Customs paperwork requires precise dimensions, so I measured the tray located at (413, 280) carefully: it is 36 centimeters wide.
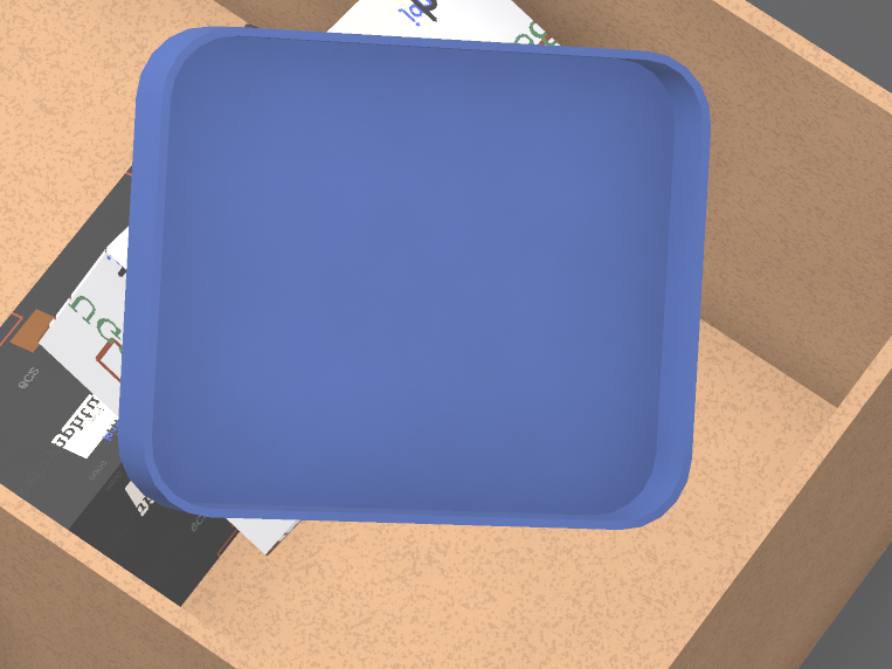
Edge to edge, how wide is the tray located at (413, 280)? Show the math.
Real size ≈ 36.0 cm (your figure)
Answer: 36.0 cm
